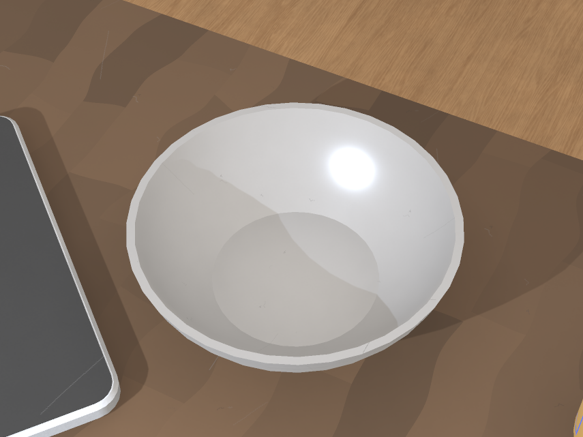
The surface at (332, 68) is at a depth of 174.9 centimeters.
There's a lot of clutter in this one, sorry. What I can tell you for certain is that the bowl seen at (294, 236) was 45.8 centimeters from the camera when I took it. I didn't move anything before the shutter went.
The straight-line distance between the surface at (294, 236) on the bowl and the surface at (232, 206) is 2.9 centimeters.
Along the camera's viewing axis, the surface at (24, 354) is 41.6 centimeters out.
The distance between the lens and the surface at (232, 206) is 46.1 centimeters.
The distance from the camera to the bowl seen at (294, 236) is 45.8 centimeters.
